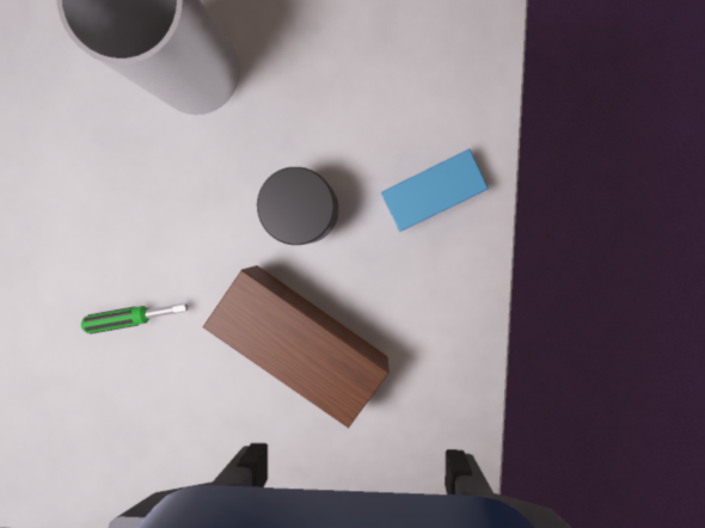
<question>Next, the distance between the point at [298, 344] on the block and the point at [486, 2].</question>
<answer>0.305 metres</answer>
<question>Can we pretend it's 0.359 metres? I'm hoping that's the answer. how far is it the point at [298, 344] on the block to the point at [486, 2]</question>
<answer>0.305 metres</answer>
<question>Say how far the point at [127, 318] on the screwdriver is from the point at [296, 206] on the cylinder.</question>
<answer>0.171 metres</answer>
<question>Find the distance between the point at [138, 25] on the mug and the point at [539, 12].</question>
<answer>1.225 metres</answer>
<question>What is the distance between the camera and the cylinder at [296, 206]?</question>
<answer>0.338 metres</answer>
